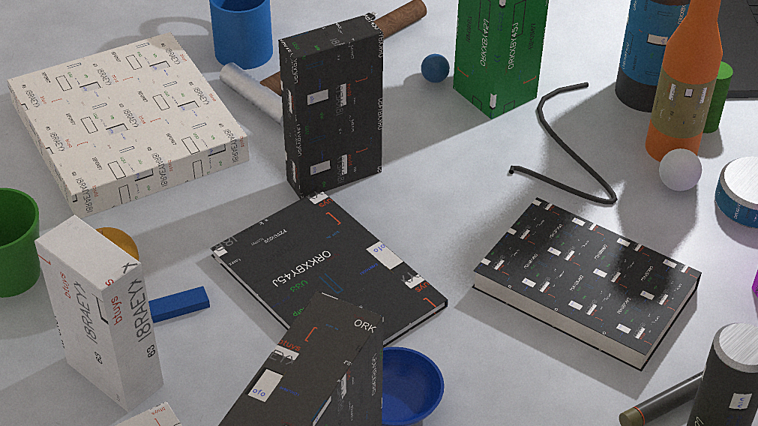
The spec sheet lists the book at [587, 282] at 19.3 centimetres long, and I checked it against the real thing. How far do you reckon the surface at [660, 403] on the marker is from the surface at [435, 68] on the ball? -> Around 51.6 centimetres
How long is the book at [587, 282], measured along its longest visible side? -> 19.3 centimetres
